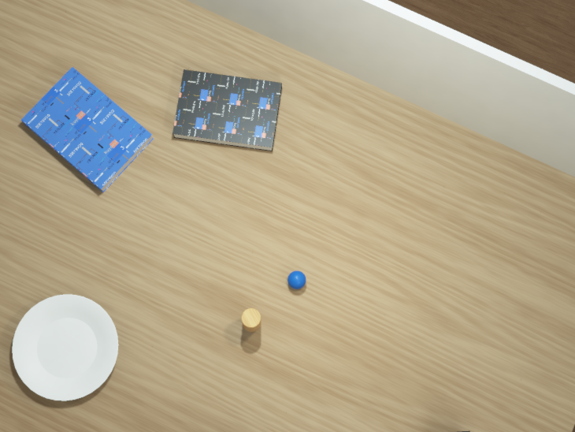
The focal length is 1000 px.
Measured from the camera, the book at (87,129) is 2.2 meters away.
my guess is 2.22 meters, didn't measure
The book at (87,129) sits 2.2 meters from the camera.
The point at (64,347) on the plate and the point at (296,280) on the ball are 0.51 meters apart.
